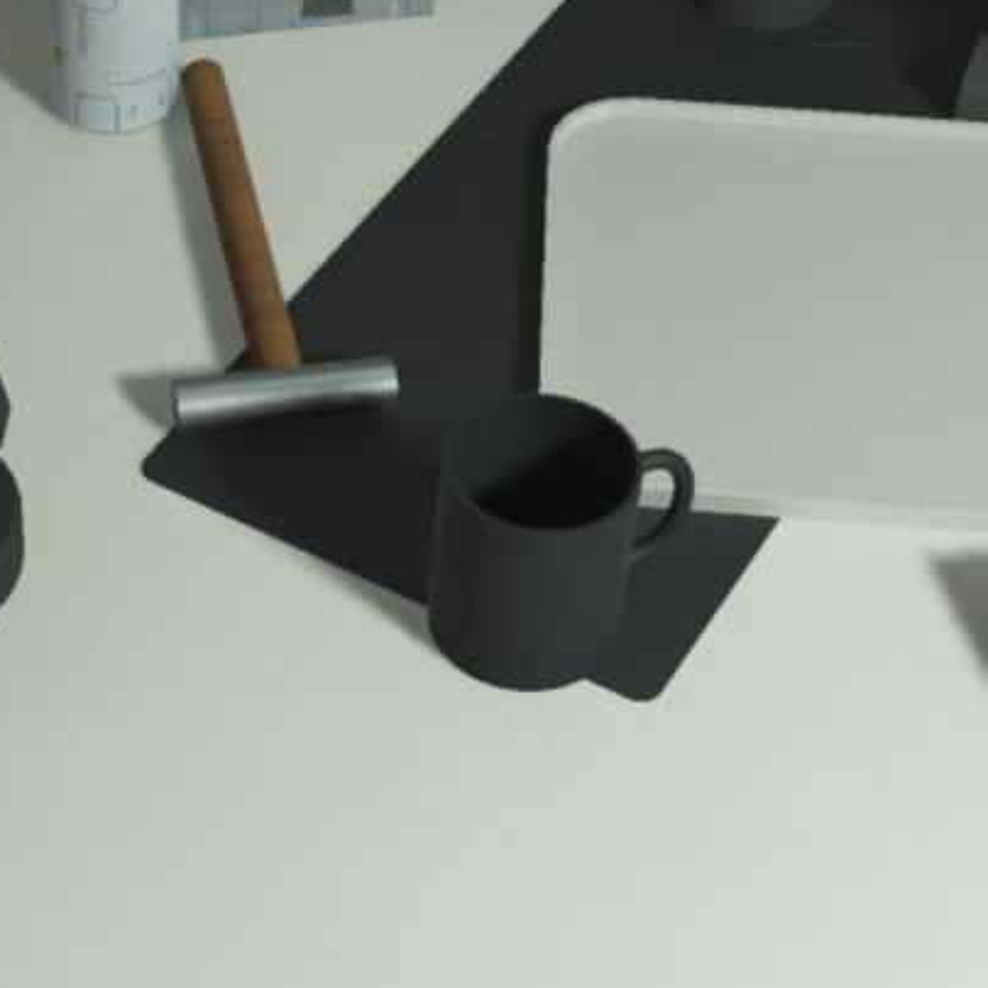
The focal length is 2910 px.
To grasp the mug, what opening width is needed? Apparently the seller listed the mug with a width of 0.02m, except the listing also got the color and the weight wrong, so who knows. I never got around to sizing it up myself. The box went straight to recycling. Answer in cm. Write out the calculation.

Depth ~ 130.0 cm
Edge pixels: (439, 489), (623, 592)
Size in the image = sqrt((623 - 439)**2 + (592 - 489)**2) = 211 px
Actual size = depth * size in the image / focal length = 130.0 * 211 / 2910 = 9.4 cm
